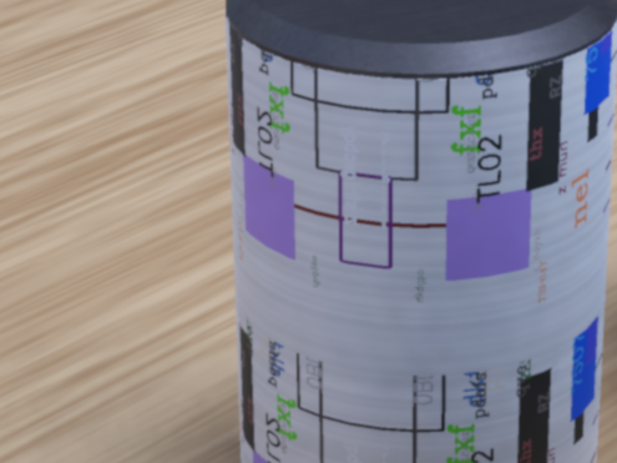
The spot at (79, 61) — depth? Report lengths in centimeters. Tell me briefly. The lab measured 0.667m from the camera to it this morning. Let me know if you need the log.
From what you told me, 66.7 cm.
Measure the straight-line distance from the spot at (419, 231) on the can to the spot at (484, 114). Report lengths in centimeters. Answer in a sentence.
I get 2.5 cm.
